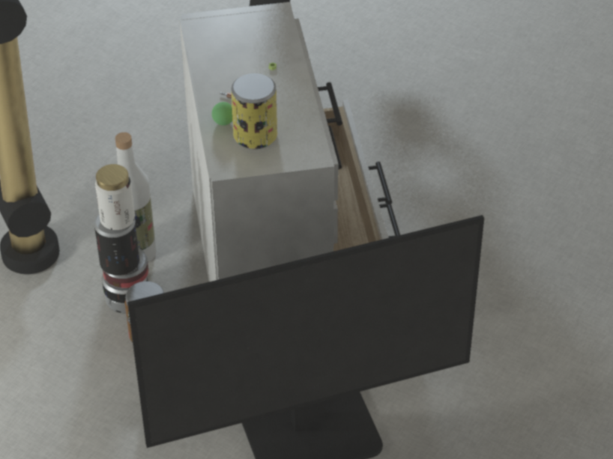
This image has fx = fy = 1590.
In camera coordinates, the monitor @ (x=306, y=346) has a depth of 261cm.
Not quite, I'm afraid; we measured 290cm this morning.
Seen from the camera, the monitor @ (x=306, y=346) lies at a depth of 290cm.
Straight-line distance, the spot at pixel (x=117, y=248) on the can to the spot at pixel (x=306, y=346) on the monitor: 50cm.
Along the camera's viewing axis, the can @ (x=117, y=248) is 317cm out.
